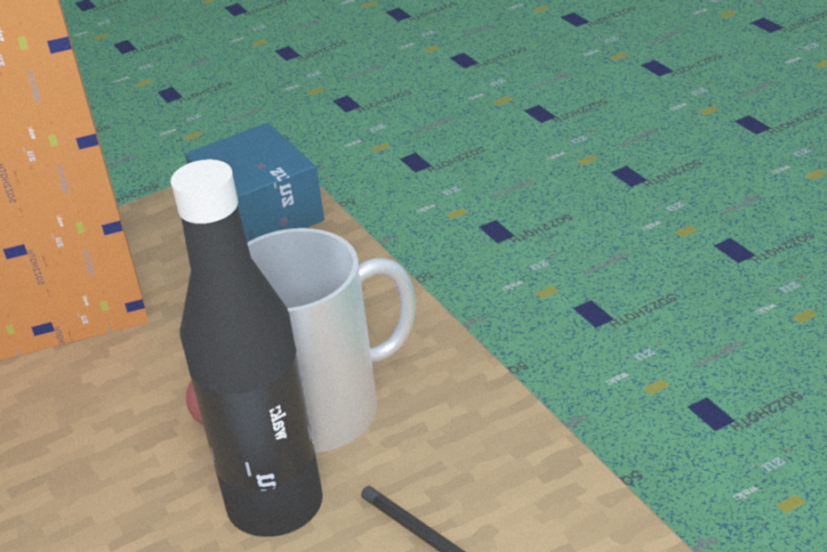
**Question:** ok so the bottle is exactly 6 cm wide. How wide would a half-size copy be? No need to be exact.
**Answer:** 3 cm.

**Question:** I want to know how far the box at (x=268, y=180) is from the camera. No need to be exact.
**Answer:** 98 cm.

